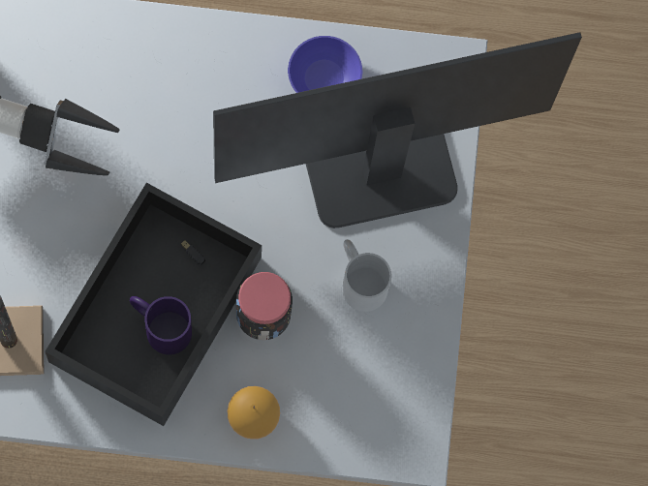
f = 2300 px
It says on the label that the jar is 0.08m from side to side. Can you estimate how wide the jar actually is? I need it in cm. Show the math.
Actual size ~ 8.0 cm (as stated)
No estimate is needed, so the answer is 8.0 cm.
